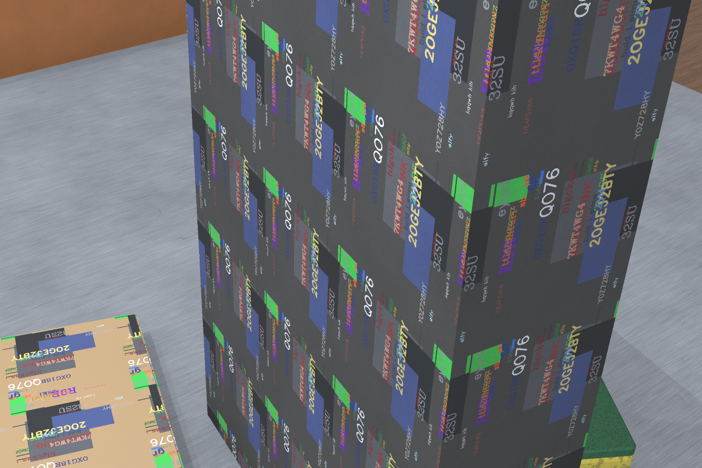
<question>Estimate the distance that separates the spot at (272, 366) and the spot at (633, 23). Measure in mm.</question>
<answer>about 217 millimetres</answer>
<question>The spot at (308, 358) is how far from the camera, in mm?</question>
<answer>about 366 millimetres</answer>
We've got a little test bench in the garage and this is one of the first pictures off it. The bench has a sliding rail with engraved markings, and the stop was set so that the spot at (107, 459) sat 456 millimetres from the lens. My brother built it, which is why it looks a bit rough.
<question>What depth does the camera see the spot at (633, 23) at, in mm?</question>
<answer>about 241 millimetres</answer>
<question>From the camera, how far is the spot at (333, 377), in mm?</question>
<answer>about 349 millimetres</answer>
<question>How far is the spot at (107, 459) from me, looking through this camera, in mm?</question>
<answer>456 millimetres</answer>
